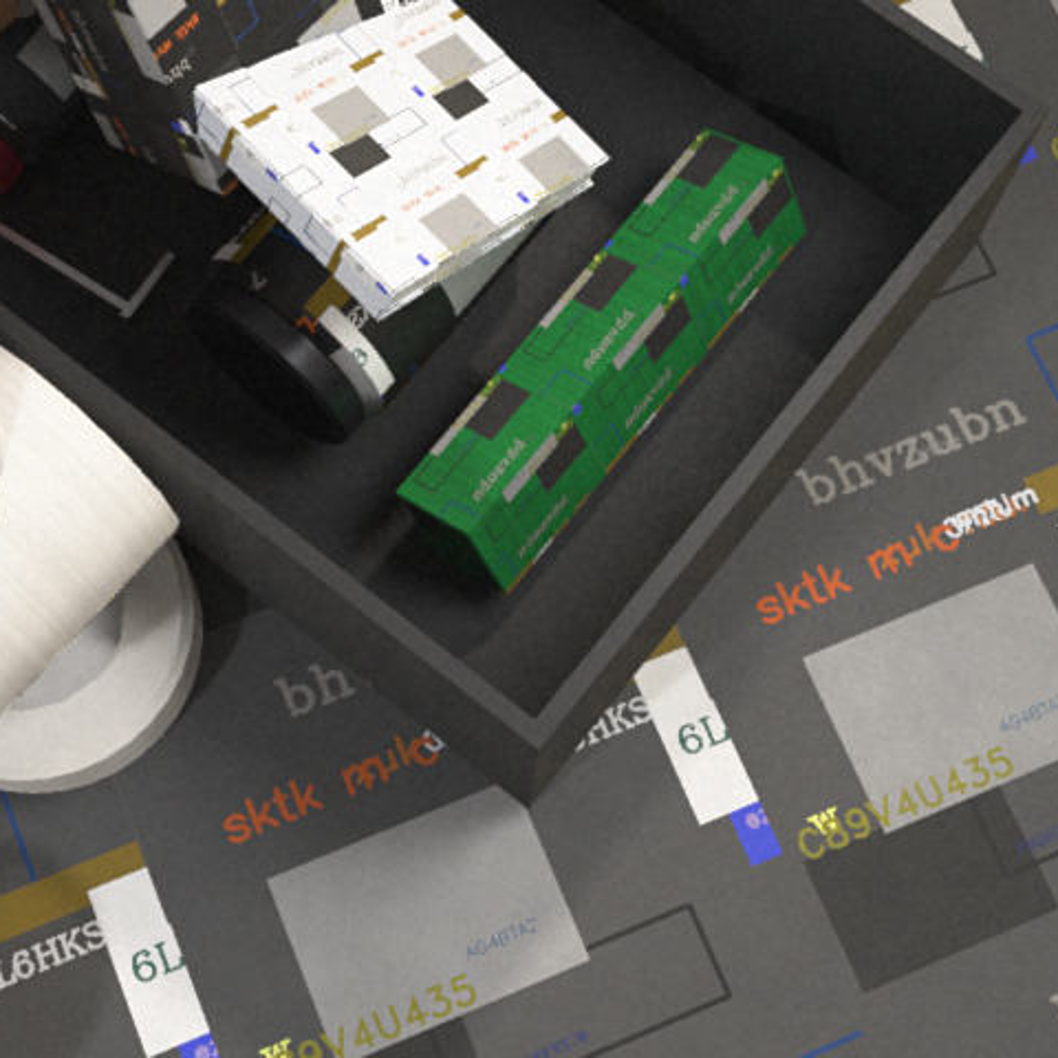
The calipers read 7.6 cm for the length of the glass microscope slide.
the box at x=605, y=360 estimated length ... 20.4 cm
